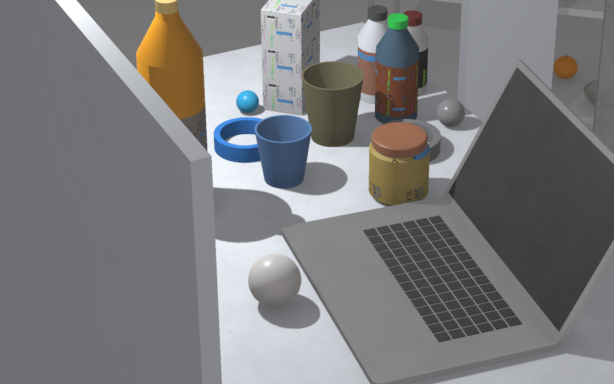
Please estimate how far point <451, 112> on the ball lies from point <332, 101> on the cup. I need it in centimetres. About 19 cm.
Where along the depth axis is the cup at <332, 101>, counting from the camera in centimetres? About 230 cm.
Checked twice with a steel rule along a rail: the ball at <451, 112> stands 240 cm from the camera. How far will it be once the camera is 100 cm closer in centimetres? 140 cm.
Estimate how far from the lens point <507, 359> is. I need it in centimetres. About 193 cm.
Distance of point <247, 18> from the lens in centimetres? About 442 cm.
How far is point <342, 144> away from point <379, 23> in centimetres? About 21 cm.
